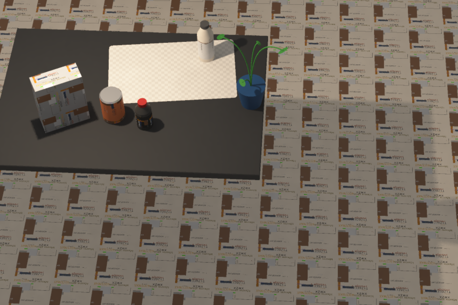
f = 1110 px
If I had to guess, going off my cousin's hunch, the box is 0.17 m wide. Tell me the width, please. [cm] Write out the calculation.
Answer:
Depth ≈ 352.1 cm
Edges: (36, 105), (84, 90)
Apparent size = √((84 − 36)² + (105 − 90)²) = 50 px
Physical size = depth × apparent size / focal length = 352.1 × 50 / 1110 = 15.9 cm
